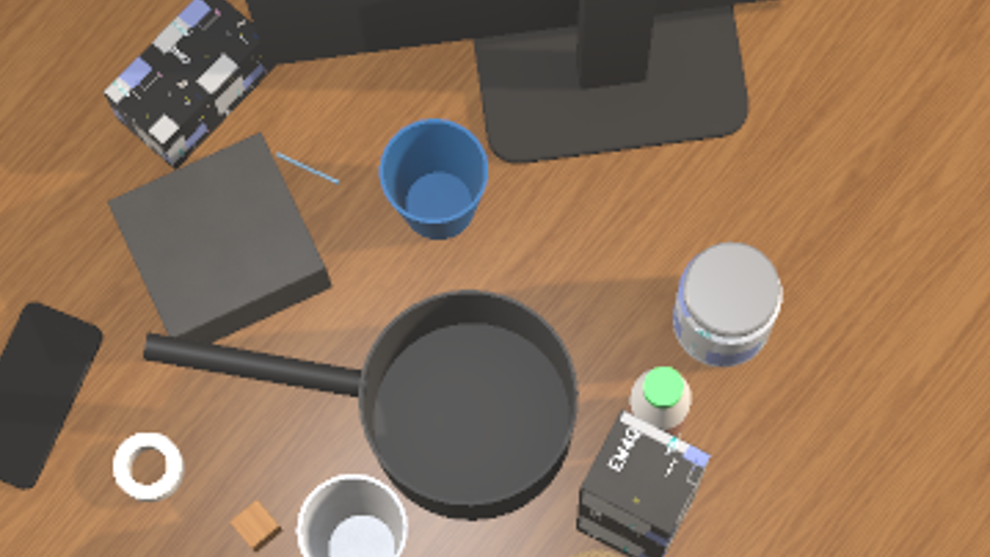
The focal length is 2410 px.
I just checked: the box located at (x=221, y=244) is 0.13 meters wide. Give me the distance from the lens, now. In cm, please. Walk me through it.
Actual size ≈ 13.0 cm (your figure)
Edges: (145, 278), (295, 209)
Size in the image = √((295 - 145)² + (278 - 209)²) = 165 px
Depth = focal length · actual size / size in the image = 2410 · 13.0 / 165 = 189.9 cm
